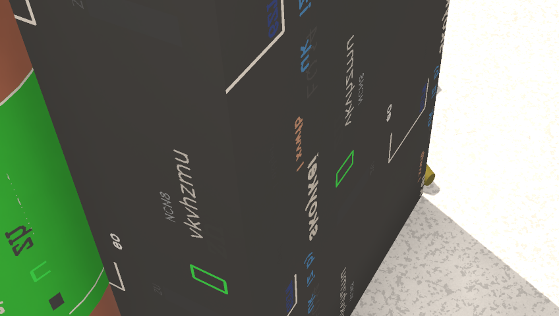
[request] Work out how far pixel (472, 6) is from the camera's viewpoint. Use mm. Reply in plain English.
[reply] Pixel (472, 6) sits about 511 mm away.
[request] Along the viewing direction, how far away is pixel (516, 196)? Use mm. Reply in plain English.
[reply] That's 389 mm.
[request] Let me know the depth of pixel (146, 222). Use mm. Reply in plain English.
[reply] It's 226 mm away.
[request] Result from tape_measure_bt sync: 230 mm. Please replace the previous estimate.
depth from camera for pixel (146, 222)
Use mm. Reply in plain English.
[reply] From what you told me, 230 mm.
